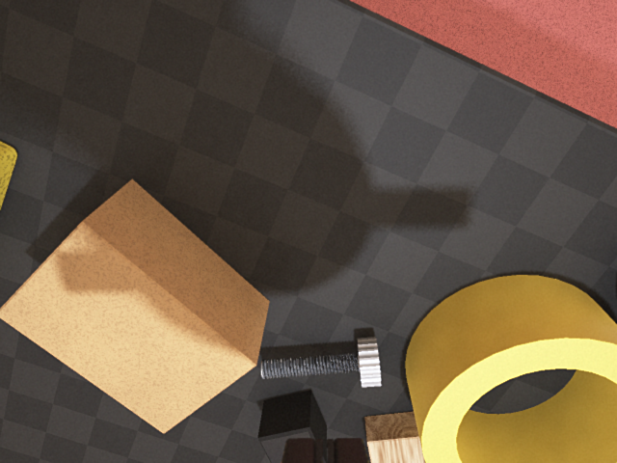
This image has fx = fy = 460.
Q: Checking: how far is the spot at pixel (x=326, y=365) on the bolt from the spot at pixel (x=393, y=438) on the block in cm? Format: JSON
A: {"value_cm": 6}
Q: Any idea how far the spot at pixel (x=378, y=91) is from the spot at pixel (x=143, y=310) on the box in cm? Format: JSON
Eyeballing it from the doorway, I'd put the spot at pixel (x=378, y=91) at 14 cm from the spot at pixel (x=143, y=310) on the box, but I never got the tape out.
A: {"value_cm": 12.8}
